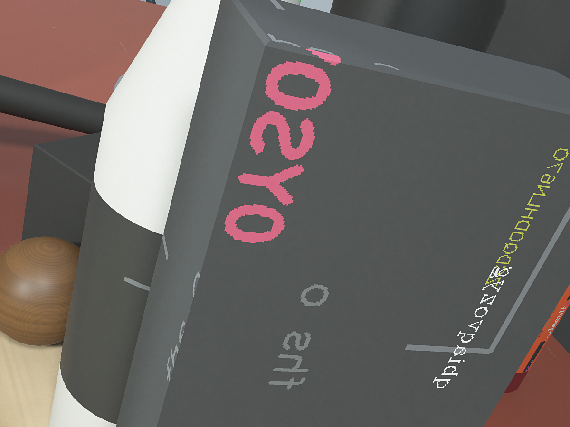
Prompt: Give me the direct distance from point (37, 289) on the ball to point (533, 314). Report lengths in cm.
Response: 19.4 centimetres

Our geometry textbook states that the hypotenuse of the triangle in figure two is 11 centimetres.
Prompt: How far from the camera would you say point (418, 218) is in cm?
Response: 12.6 centimetres

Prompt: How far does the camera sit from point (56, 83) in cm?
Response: 55.8 centimetres

